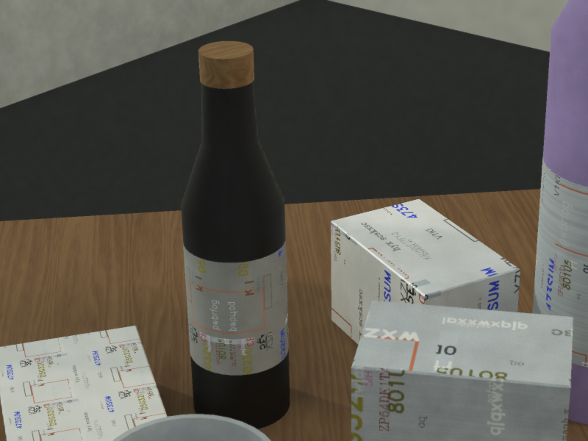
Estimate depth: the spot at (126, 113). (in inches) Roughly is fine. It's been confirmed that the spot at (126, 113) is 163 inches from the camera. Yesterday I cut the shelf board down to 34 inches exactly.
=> 163 inches
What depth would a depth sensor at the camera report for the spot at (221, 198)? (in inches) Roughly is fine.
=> 37 inches
